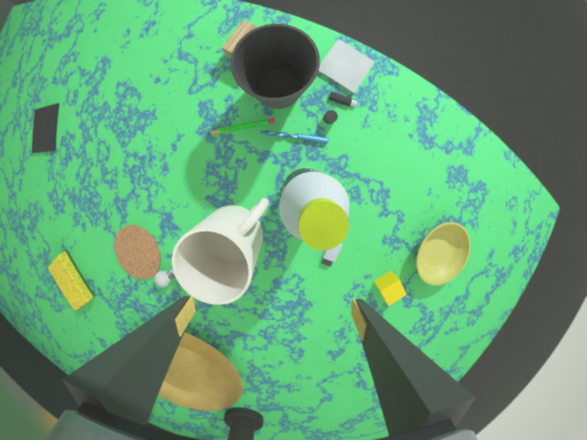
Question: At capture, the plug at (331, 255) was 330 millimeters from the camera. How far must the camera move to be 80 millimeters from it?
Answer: 250 millimeters.

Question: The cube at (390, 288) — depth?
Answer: 321 millimeters.

